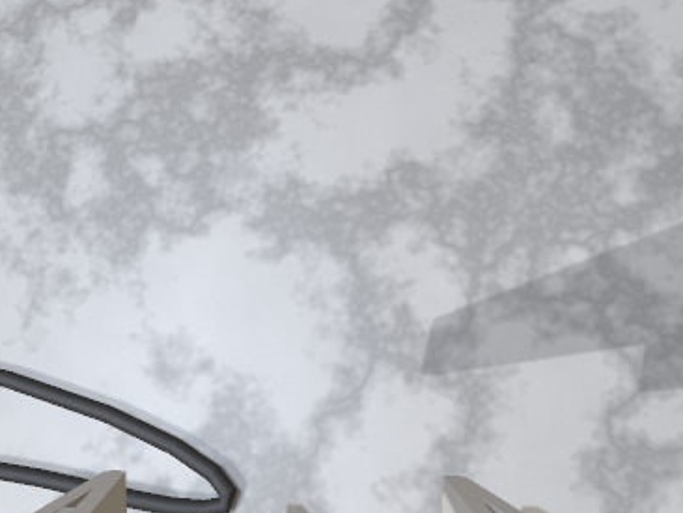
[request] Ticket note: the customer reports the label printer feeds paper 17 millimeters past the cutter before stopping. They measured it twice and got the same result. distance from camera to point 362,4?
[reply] roughly 251 millimeters
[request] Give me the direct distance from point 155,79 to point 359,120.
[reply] roughly 72 millimeters
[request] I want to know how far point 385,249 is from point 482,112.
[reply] roughly 53 millimeters
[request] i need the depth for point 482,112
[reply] roughly 238 millimeters
